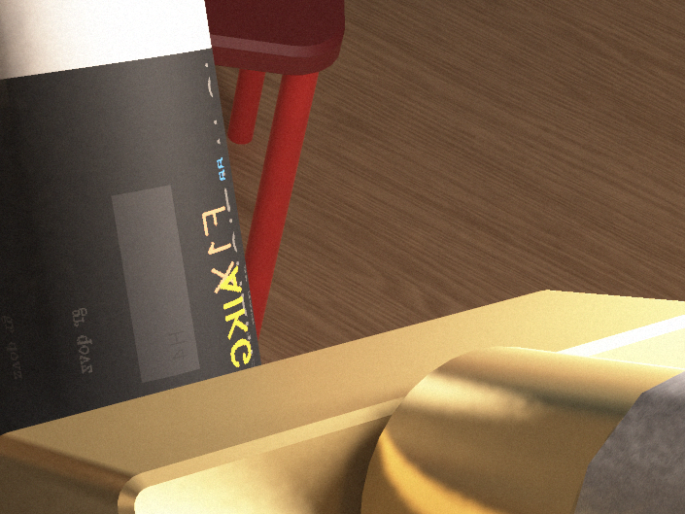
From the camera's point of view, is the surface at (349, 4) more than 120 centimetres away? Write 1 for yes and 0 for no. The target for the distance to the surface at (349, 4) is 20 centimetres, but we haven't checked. 1
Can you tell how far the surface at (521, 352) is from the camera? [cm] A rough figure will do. 27 centimetres from the camera.
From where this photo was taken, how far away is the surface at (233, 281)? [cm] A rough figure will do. Close to 38 centimetres.
